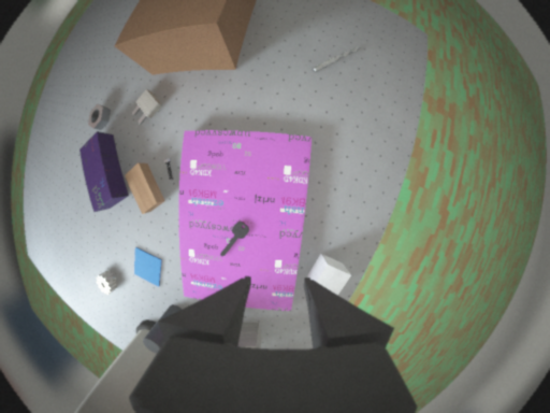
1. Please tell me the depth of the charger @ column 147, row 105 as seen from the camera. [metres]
roughly 0.21 m
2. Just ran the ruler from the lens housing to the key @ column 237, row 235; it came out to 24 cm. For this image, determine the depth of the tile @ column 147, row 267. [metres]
roughly 0.27 m
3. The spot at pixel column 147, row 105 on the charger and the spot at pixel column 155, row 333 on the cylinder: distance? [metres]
roughly 0.327 m
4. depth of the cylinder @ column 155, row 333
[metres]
roughly 0.203 m
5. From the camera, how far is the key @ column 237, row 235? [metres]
0.24 m
